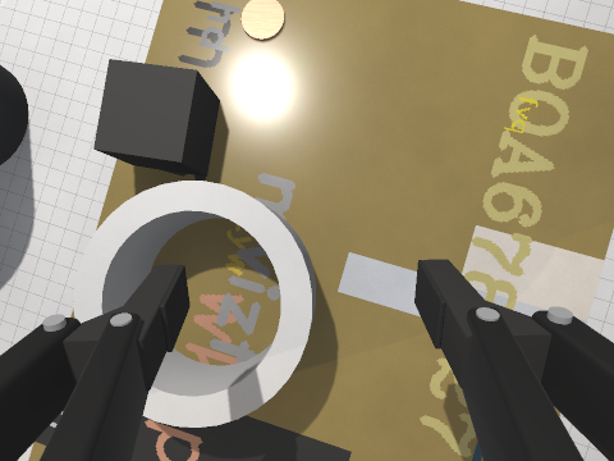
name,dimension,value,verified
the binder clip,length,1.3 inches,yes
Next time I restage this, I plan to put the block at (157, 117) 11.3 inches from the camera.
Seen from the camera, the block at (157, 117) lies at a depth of 7.6 inches.
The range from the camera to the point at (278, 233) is 7.2 inches.
